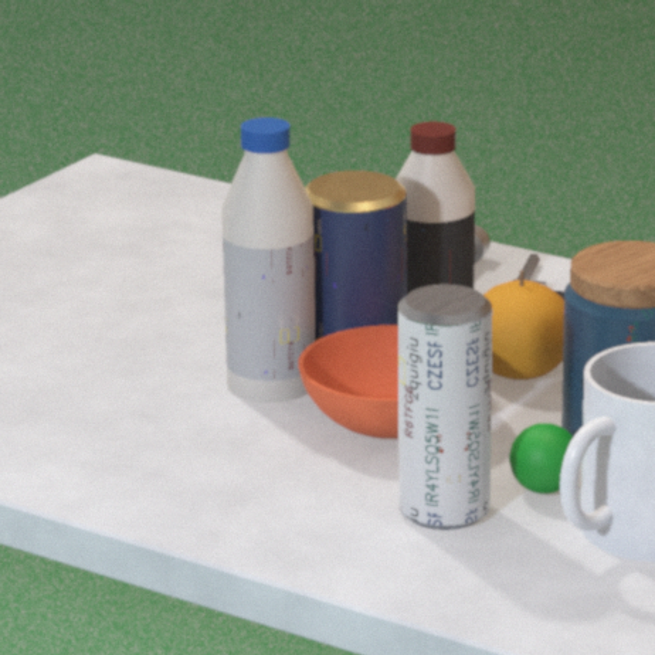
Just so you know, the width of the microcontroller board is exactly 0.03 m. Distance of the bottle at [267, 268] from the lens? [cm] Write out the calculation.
True size ≈ 5.5 cm
Opposite edges: (222, 261), (312, 259)
Apparent size = sqrt((312 - 222)^2 + (261 - 259)^2) = 90 px
Focal length ≈ 2840 px
Distance from the camera = focal length * true size / apparent size = 2840 * 5.5 / 90 = 173.6 cm
